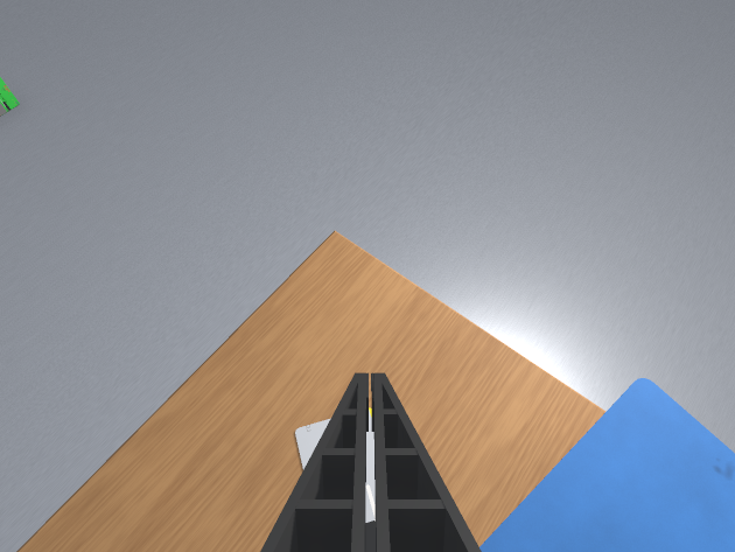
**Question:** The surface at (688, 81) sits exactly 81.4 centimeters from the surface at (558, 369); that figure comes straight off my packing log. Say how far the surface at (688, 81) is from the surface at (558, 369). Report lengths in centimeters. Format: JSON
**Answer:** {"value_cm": 81.4}

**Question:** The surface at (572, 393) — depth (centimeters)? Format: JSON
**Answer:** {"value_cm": 25.1}

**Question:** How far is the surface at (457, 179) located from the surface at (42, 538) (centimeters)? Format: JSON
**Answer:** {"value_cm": 88.8}

